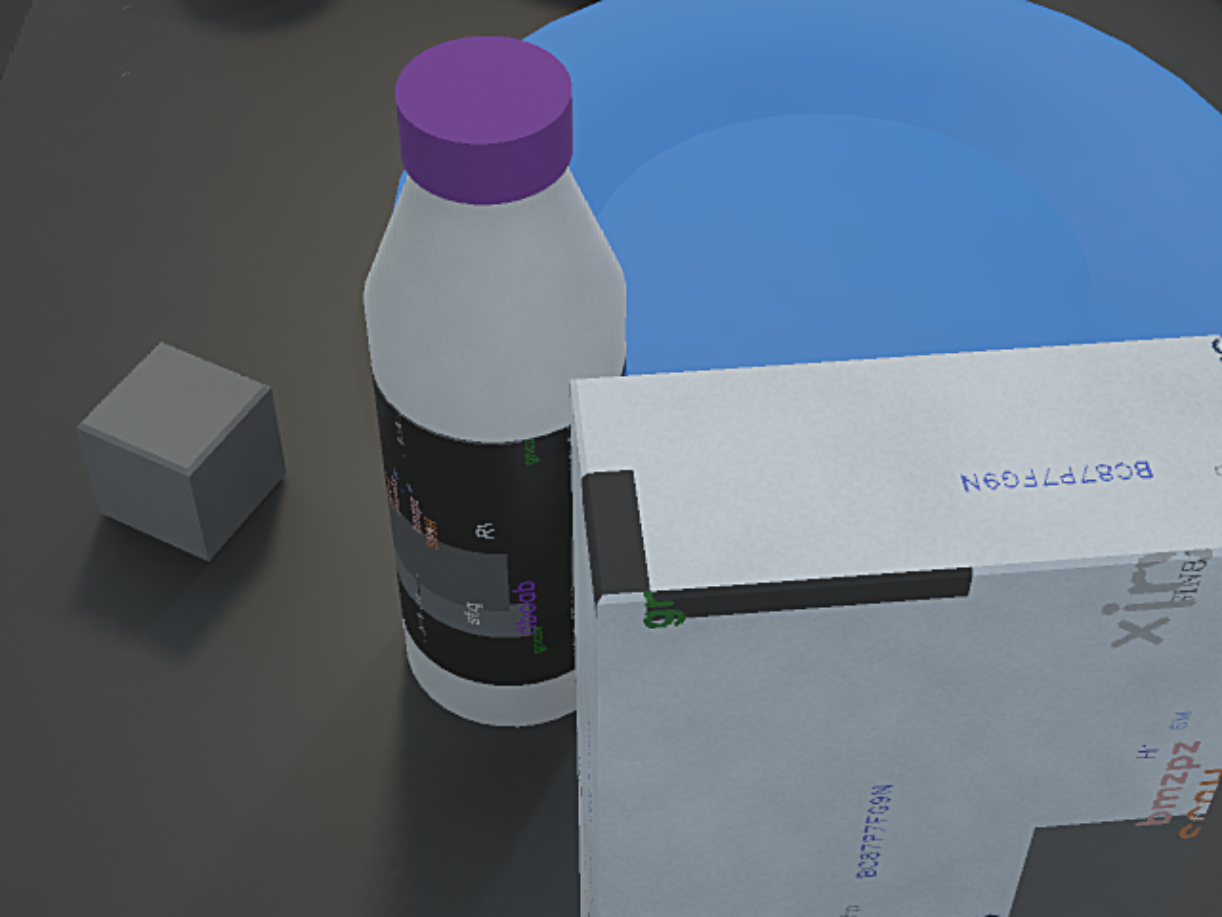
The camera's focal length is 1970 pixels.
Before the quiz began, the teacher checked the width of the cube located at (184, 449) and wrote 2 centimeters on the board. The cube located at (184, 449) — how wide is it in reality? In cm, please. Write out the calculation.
Physical size ≈ 2.0 cm (as stated)
No estimate is needed, so the answer is 2.0 cm.
